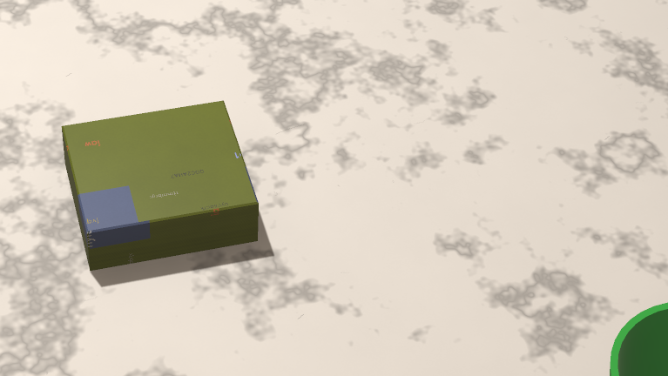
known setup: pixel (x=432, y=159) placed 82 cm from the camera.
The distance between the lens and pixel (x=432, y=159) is 82 cm.
